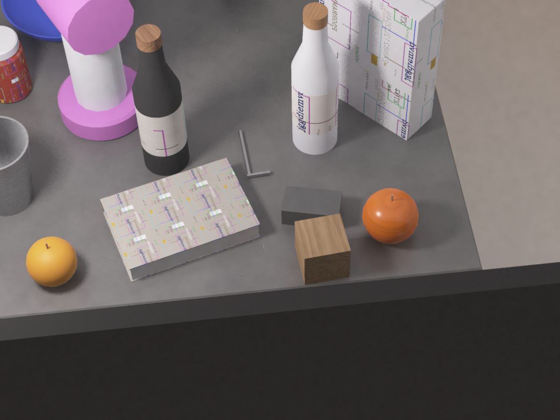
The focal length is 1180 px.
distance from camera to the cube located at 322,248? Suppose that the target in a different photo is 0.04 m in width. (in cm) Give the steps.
Real span: about 6.5 cm
Edges: (297, 253), (348, 244)
Span in the image = sqrt((348 - 297)^2 + (253 - 244)^2) = 52 px
Depth = focal length * real span / span in the image = 1180 * 6.5 / 52 = 147.5 cm
